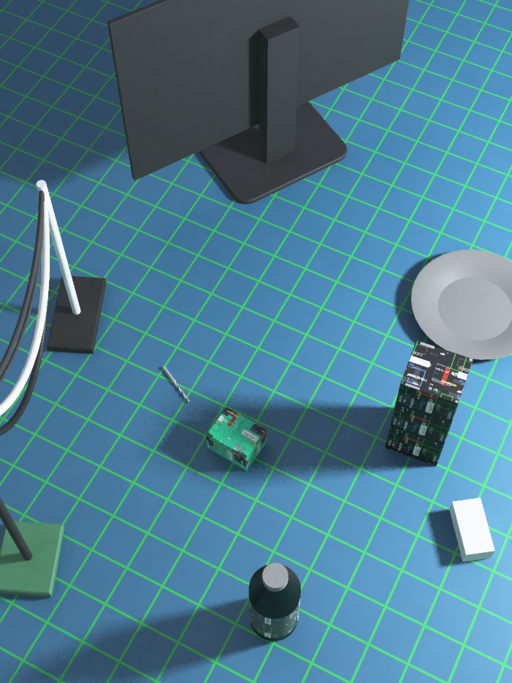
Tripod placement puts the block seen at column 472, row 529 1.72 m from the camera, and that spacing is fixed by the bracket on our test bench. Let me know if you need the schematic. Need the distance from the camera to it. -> 1.72 m.
